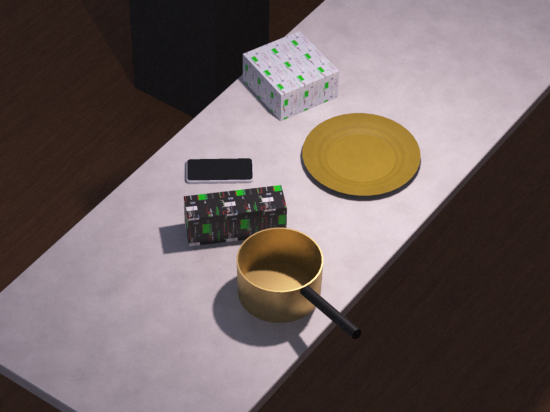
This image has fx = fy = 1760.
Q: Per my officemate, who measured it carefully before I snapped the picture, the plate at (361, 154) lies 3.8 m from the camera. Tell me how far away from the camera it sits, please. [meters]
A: 3.8 m
